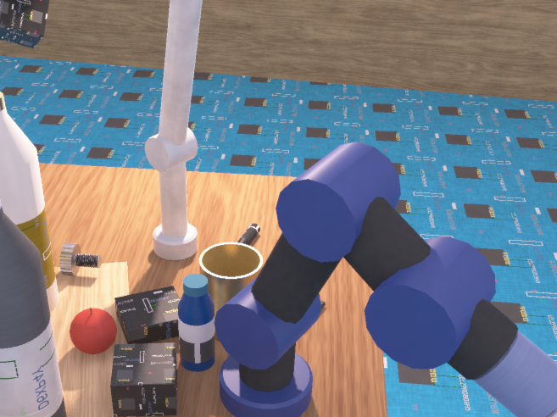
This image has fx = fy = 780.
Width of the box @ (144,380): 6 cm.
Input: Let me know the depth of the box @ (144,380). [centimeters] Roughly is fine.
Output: Around 72 cm.
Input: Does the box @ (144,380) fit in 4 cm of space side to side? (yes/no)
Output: No.
